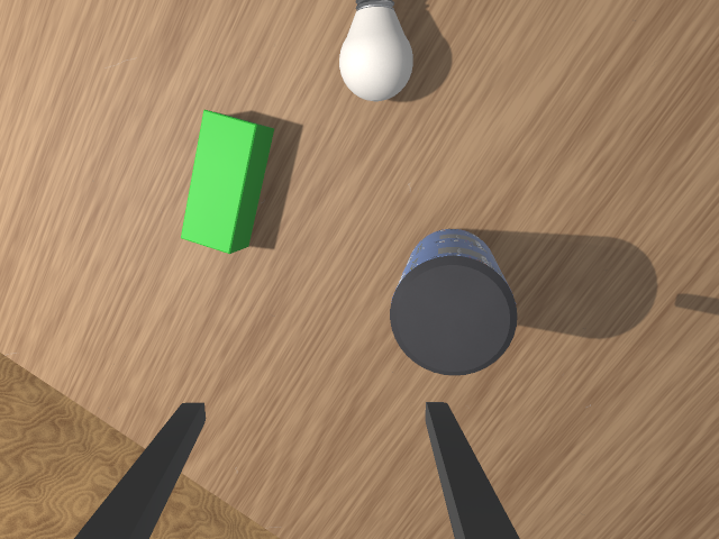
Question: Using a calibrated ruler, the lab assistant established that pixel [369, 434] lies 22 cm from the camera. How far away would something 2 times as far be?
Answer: 44 cm

